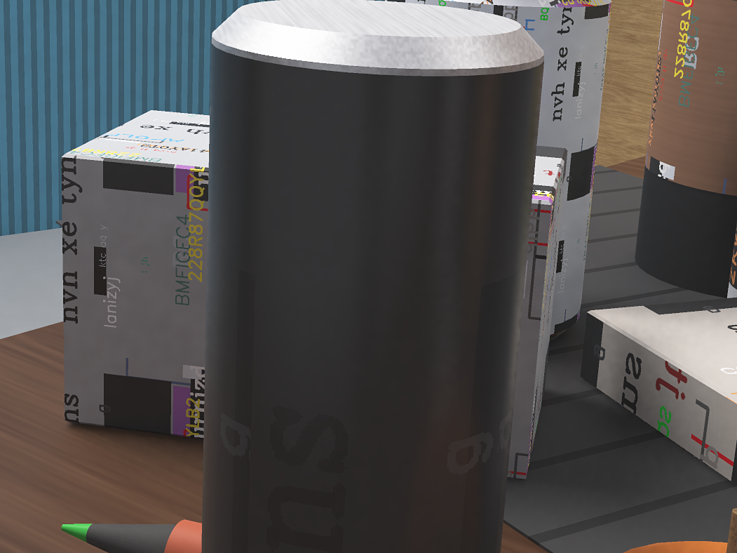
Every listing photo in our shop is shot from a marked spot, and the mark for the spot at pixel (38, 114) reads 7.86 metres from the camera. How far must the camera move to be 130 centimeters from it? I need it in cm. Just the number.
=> 656
